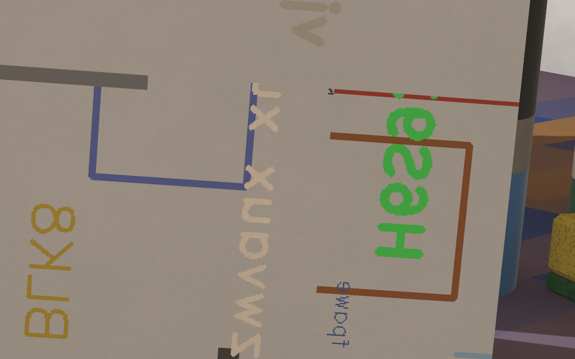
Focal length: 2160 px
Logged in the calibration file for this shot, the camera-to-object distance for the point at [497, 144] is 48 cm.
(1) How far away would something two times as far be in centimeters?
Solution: 96 cm.
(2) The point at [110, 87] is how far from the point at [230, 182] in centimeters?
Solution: 3.4 cm.
